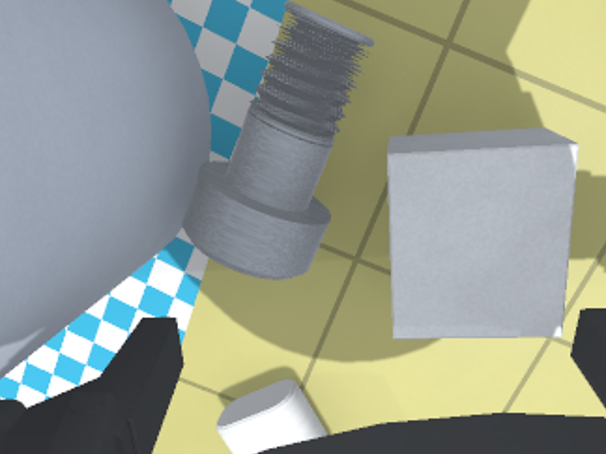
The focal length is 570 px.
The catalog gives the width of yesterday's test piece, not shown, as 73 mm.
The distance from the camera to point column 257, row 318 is 157 mm.
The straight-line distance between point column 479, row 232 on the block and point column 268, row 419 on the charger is 75 mm.
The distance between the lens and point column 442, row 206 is 112 mm.
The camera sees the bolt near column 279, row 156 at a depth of 118 mm.
